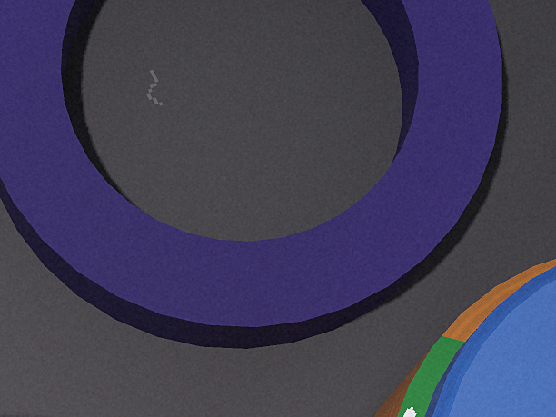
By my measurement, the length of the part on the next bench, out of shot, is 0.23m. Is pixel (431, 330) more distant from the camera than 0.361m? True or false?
true
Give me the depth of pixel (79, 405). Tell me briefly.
Approximately 0.443m.
